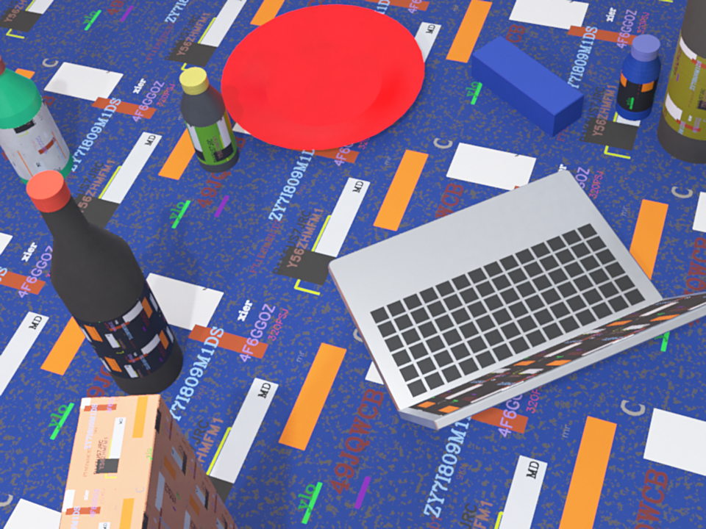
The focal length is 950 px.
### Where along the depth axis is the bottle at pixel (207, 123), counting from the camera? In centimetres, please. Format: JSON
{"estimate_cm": 108.6}

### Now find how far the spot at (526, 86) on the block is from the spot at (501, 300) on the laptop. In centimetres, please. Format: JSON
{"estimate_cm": 29}

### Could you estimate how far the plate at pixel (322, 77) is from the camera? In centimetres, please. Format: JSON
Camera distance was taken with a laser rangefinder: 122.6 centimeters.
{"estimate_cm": 122.6}

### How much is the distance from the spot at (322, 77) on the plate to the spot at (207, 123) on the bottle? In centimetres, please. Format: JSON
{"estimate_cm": 20.5}

